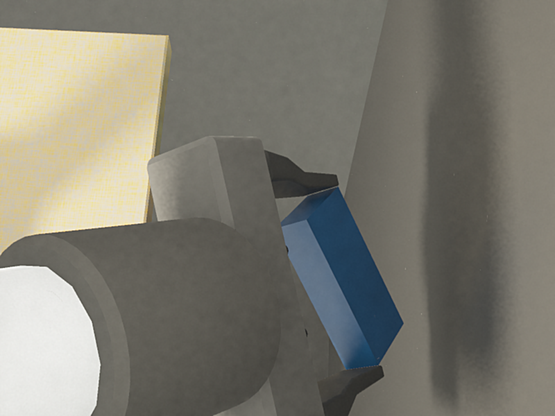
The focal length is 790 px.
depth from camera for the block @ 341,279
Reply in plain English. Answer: Close to 35.5 centimetres.
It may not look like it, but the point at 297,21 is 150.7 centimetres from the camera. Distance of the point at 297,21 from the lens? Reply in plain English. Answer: That's given as 150.7 centimetres.
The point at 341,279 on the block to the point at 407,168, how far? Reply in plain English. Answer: I get 19.6 centimetres.
